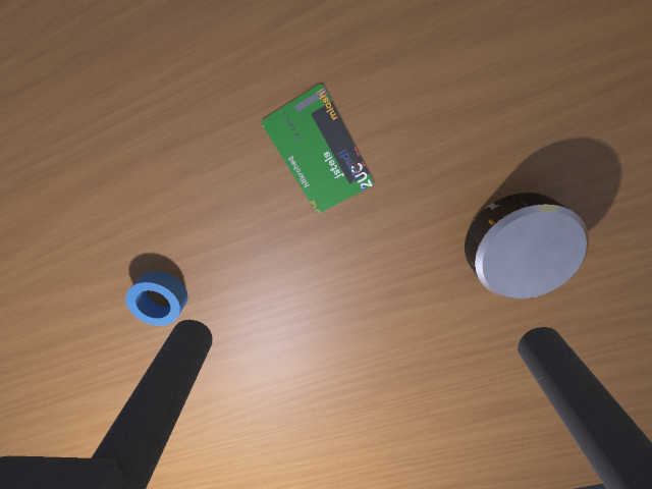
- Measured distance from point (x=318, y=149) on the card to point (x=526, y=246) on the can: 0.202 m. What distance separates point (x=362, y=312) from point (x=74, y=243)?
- Straight-line distance, point (x=362, y=312) to point (x=74, y=243): 0.315 m.
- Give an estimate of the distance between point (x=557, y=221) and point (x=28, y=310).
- The distance from point (x=557, y=221) to point (x=28, y=310) is 0.564 m.
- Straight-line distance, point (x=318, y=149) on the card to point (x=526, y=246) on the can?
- In the real scene, point (x=318, y=149) on the card and point (x=526, y=246) on the can are separated by 0.202 m, point to point.
